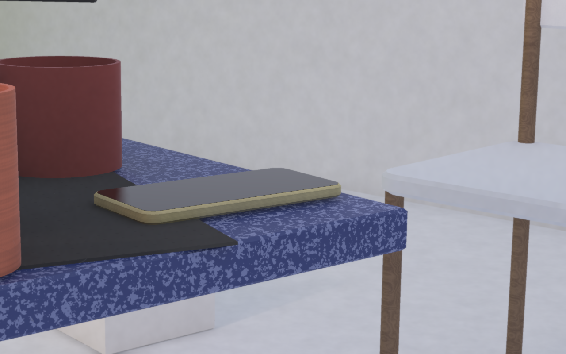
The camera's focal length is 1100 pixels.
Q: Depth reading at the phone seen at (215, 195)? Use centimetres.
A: around 68.4 cm
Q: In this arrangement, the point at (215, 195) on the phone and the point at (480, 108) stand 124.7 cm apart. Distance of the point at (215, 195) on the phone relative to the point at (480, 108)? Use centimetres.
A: 124.7 cm
